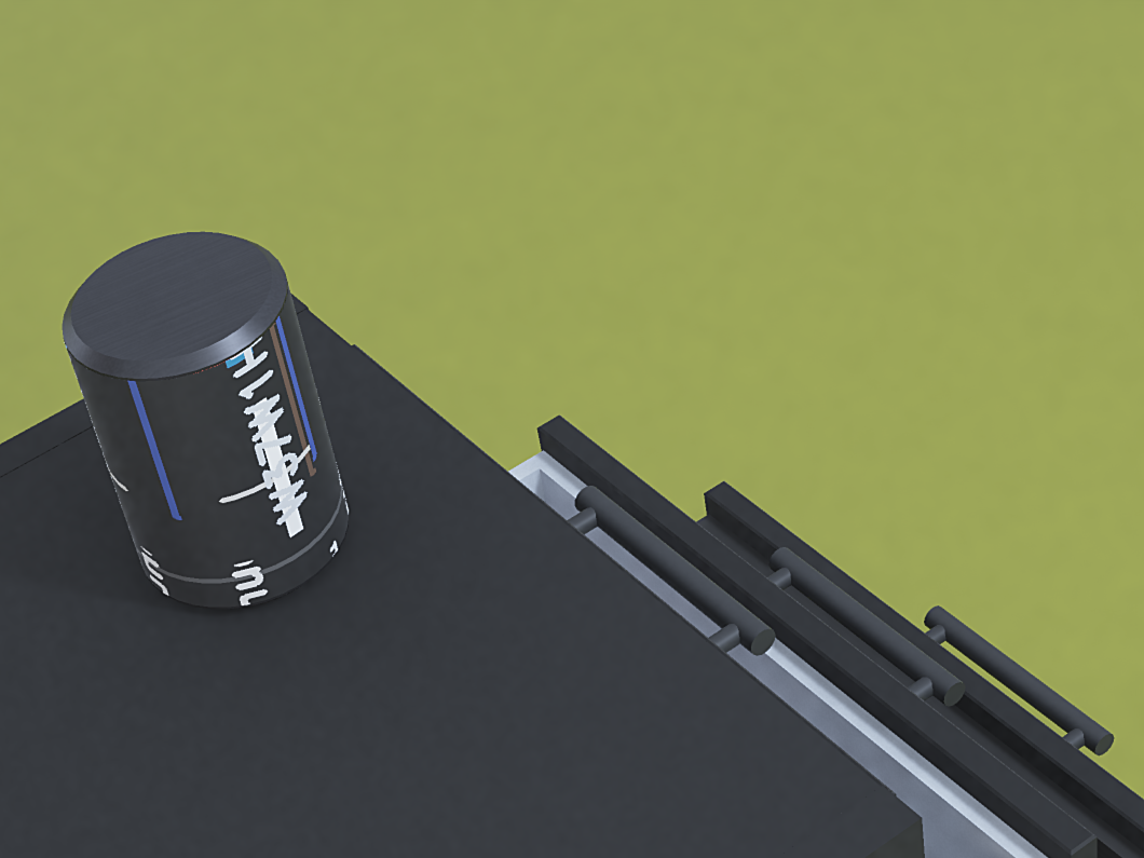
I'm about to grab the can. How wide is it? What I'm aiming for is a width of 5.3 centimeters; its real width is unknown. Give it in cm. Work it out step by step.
Depth ≈ 82.8 cm
Edges: (104, 455), (314, 385)
Size in pixels = √((314 − 104)² + (455 − 385)²) = 221 px
Focal length ≈ 2540 px
Real size = depth × size in pixels / focal length = 82.8 × 221 / 2540 = 7.2 cm
